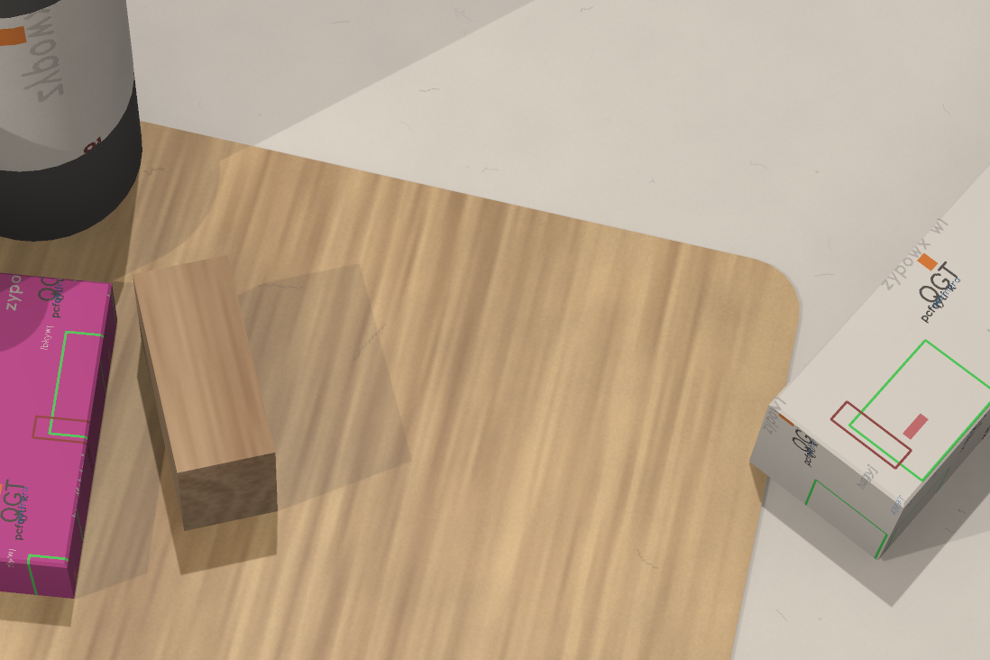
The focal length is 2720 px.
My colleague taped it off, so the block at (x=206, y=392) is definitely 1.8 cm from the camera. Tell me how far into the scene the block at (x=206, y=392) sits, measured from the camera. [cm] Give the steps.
1.8 cm can't be right, so I'll go by the picture.
Real span ≈ 2.7 cm
Opposite edges: (156, 403), (257, 380)
Span in pixels = √((257 − 156)² + (403 − 380)²) = 104 px
Distance from the camera = focal length × real span / span in pixels = 2720 × 2.7 / 104 = 70.6 cm
